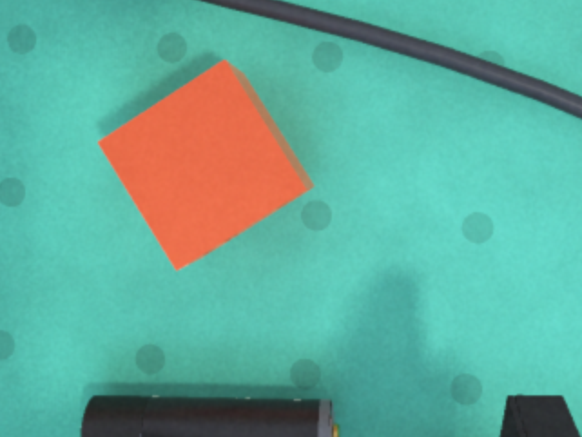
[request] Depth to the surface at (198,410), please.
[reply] 17 cm.
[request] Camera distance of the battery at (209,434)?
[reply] 16.7 cm.
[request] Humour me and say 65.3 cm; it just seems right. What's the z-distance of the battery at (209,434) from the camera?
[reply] 16.7 cm.
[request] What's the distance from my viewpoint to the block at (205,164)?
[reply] 15.5 cm.
